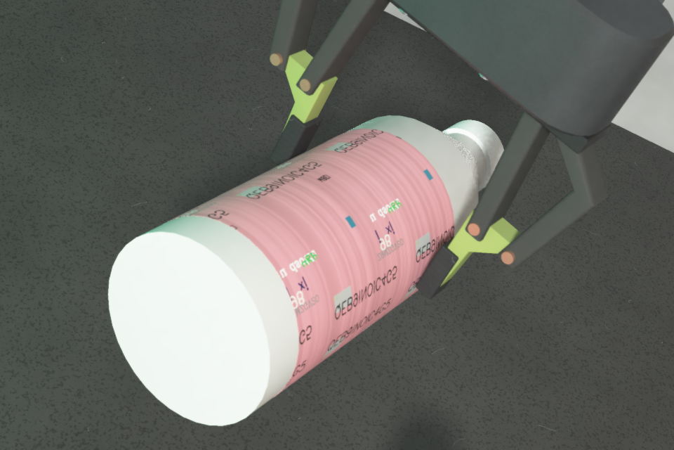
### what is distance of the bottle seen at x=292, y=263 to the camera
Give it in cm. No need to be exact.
Roughly 38 cm from the viewpoint.

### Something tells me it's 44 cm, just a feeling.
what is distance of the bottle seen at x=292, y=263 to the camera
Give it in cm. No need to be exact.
38 cm or so.

